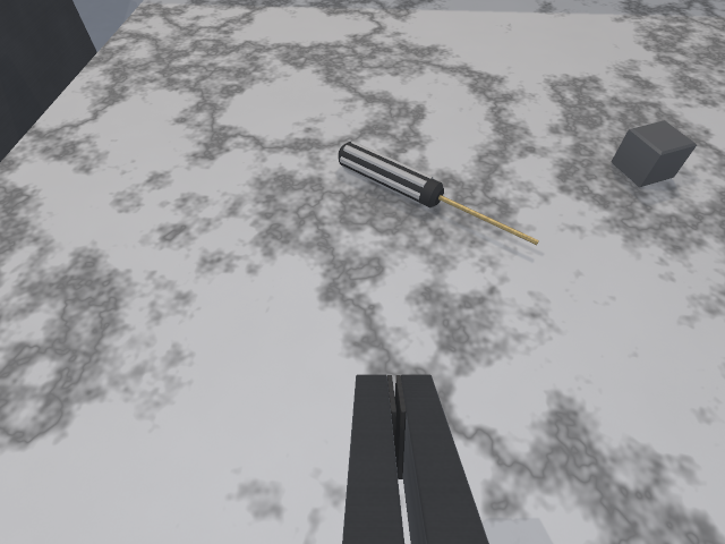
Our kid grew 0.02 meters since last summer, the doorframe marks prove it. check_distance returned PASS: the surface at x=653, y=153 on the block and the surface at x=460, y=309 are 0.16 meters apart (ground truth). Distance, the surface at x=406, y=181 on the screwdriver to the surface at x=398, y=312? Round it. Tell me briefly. Straight line: 0.09 meters.
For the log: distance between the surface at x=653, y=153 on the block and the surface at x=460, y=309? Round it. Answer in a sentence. That's given as 0.16 meters.
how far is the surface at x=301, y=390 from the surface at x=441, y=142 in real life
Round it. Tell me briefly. Straight line: 0.2 meters.
